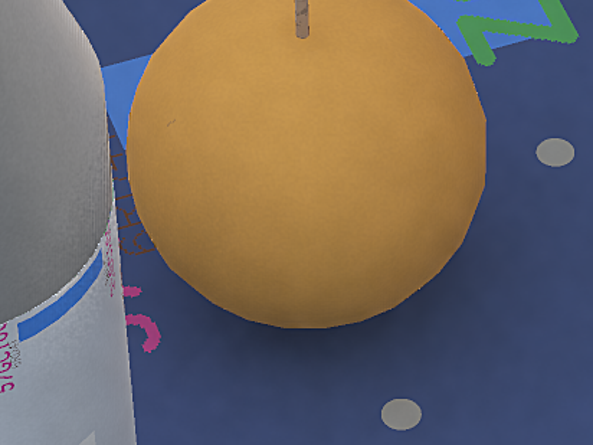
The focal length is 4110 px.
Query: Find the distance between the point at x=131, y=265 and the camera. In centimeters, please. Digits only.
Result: 80.8
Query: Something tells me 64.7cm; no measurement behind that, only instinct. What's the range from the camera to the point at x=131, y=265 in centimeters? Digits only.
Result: 80.8
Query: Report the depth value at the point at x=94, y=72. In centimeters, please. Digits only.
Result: 64.7
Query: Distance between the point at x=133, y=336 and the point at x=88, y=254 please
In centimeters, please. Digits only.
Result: 14.1
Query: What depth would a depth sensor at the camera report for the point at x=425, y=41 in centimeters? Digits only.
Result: 76.8
